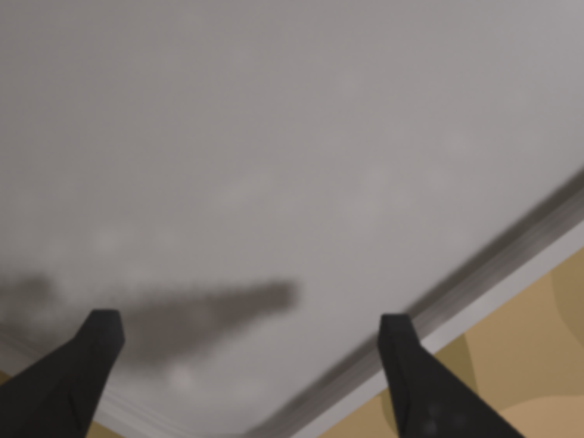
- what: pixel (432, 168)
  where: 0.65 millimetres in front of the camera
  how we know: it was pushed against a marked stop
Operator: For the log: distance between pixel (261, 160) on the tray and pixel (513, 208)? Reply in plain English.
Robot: About 80 millimetres.
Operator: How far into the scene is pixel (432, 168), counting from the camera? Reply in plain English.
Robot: 0.65 millimetres can't be right. It looks like about 130 millimetres.
